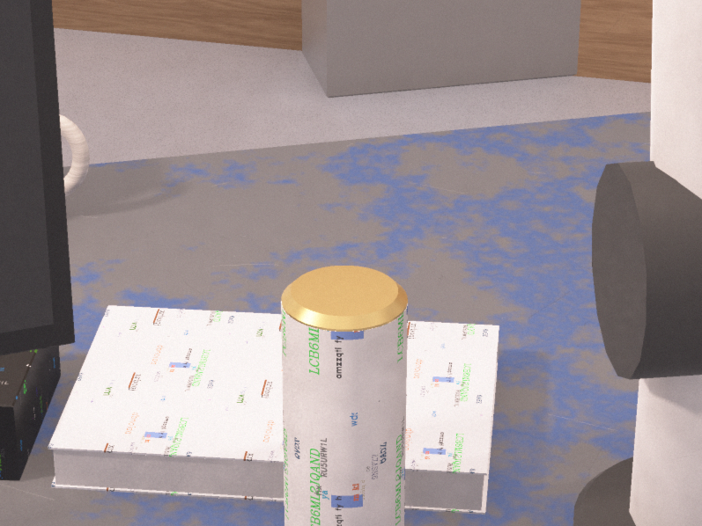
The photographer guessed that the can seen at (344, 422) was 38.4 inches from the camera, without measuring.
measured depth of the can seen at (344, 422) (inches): 34.6
